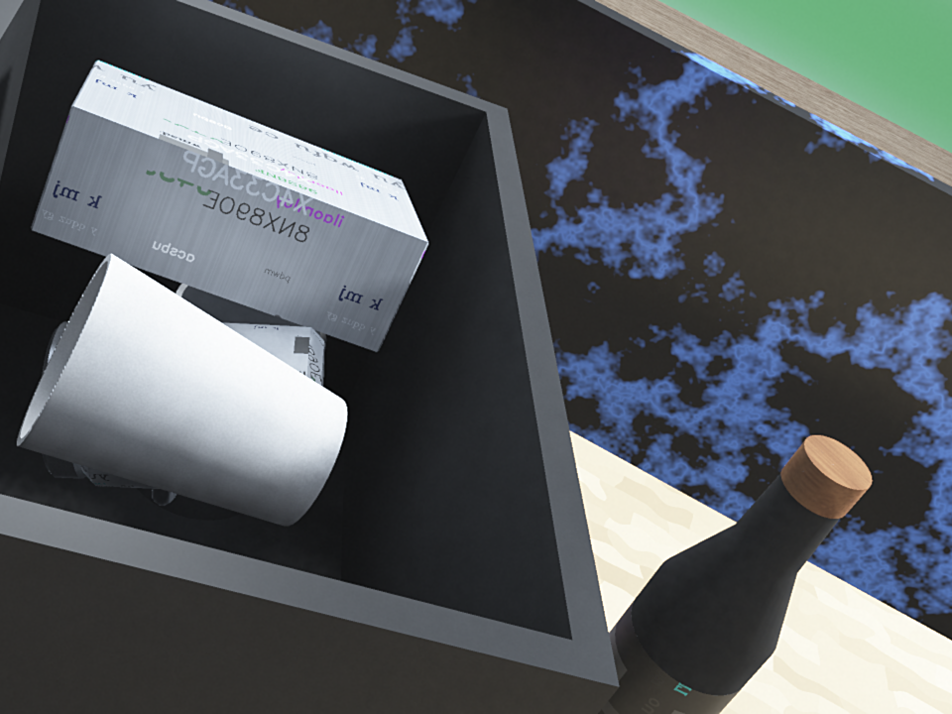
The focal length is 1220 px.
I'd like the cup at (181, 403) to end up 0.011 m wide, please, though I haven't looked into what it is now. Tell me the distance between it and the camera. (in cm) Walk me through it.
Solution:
Real size ≈ 6.4 cm
Edge pixels: (154, 486), (232, 330)
Apparent size = √((232 - 154)² + (486 - 330)²) = 174 px
Distance = focal length · real size / apparent size = 1220 · 6.4 / 174 = 44.9 cm
